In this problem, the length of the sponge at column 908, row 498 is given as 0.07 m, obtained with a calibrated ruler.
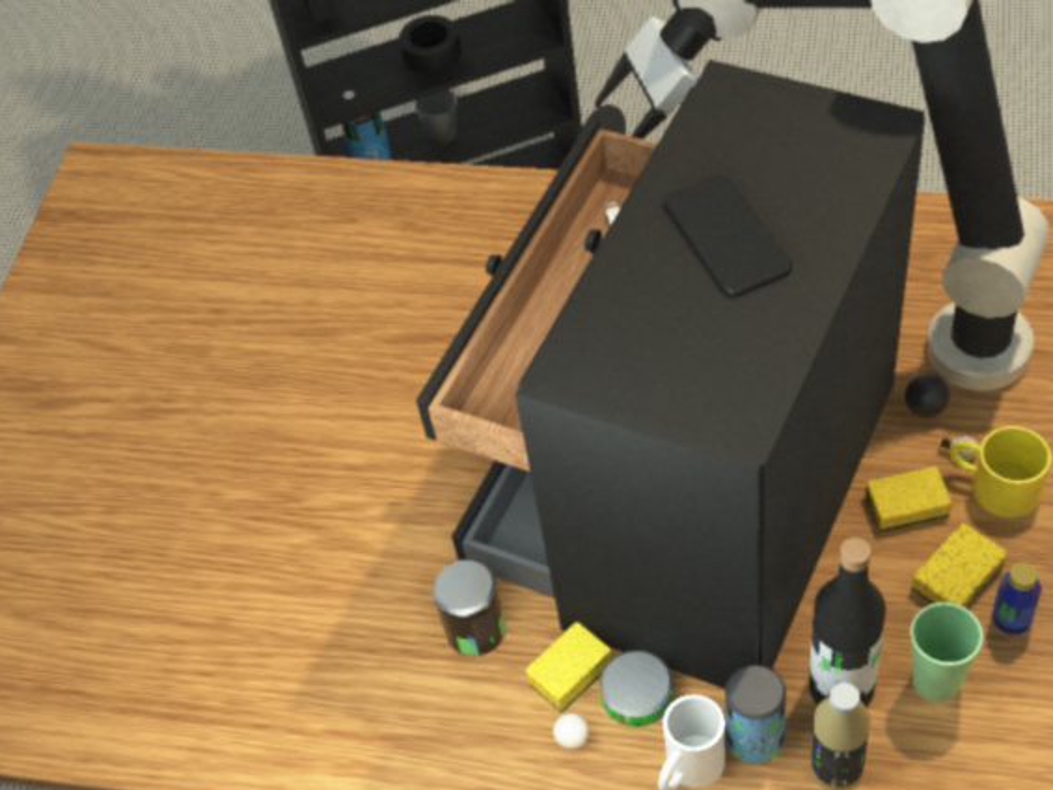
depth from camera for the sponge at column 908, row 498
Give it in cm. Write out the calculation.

Actual span = 7.0 cm, as given
Opposite edges: (872, 507), (946, 490)
Apparent span = √((946 - 872)² + (507 - 490)²) = 76 px
Focal length ≈ 1630 px
Distance = focal length · actual span / apparent span = 1630 · 7.0 / 76 = 150.1 cm
